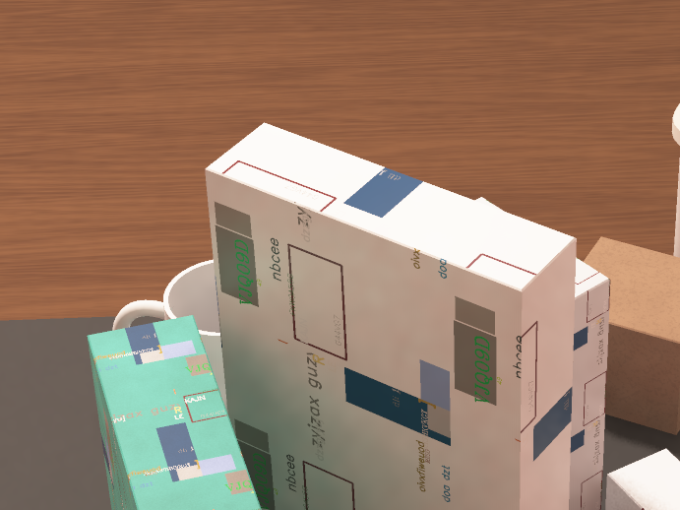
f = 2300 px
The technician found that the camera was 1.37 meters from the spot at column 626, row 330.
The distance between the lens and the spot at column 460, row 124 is 3.27 meters.
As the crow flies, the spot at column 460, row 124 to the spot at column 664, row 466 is 1.97 meters.
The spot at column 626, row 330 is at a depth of 1.37 meters.
